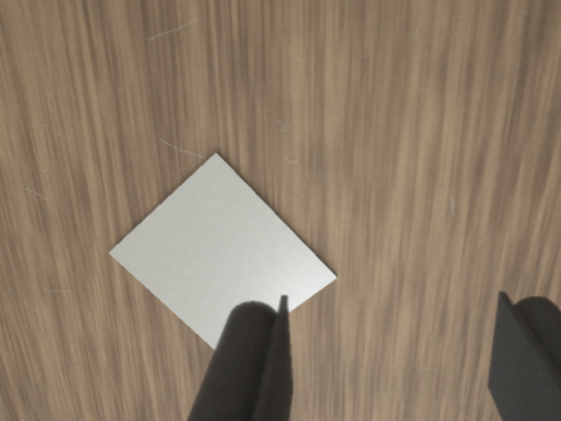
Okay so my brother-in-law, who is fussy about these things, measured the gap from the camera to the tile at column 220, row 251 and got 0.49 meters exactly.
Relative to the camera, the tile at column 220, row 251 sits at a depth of 0.49 meters.
